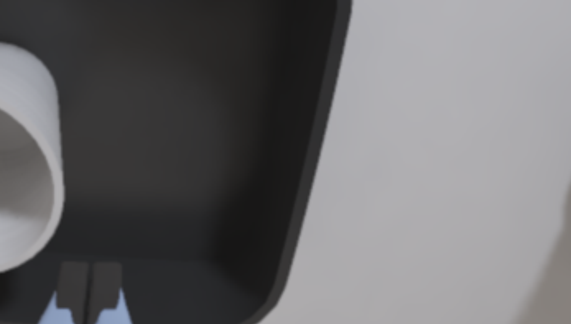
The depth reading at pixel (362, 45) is 28.1 cm.
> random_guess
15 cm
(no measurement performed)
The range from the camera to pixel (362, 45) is 28.1 cm.
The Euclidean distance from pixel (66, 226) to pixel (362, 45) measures 16.8 cm.
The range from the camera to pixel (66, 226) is 29.2 cm.
